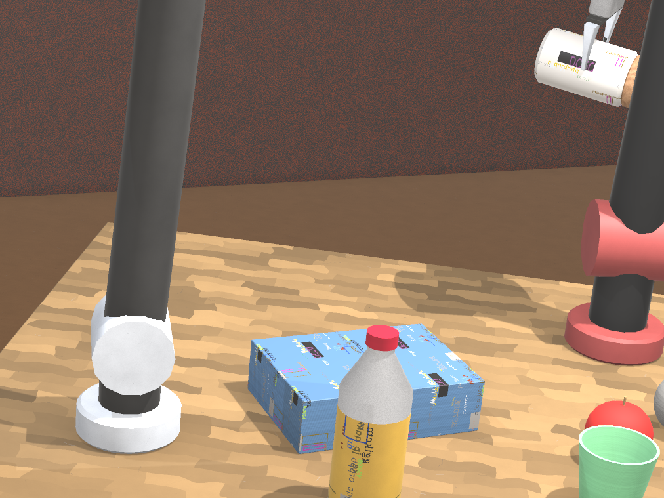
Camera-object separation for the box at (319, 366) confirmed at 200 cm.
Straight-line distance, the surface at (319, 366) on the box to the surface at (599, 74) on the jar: 92 cm.
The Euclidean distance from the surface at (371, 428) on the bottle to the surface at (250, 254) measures 92 cm.
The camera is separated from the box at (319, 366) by 200 cm.
